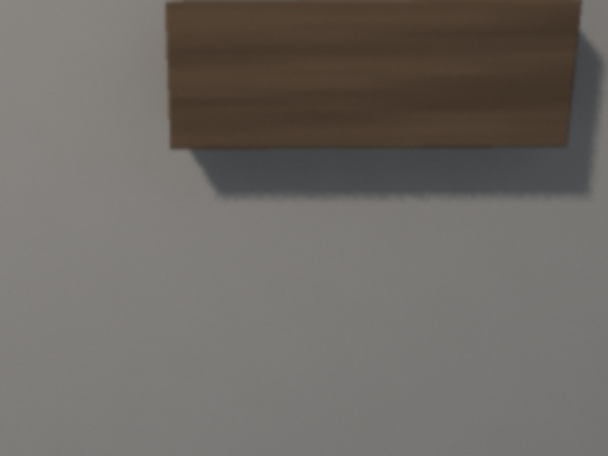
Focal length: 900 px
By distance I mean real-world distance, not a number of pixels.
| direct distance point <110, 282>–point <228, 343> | 3 cm. |
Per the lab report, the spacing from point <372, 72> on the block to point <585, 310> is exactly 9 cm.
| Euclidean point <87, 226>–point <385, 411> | 9 cm. |
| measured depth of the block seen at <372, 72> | 20 cm. |
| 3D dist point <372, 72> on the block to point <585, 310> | 9 cm. |
